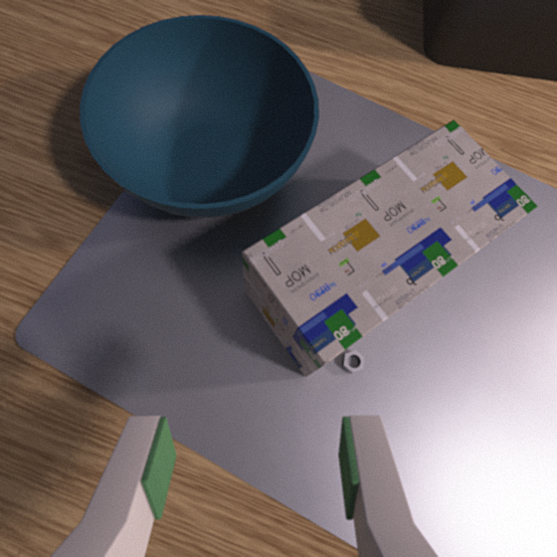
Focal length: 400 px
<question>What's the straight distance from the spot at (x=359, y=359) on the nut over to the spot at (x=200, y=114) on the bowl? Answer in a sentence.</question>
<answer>Taking depth into account, the spot at (x=359, y=359) on the nut and the spot at (x=200, y=114) on the bowl are 22 cm apart.</answer>
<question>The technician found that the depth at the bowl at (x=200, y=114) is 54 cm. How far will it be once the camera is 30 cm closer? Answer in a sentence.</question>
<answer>That comes to 24 cm.</answer>
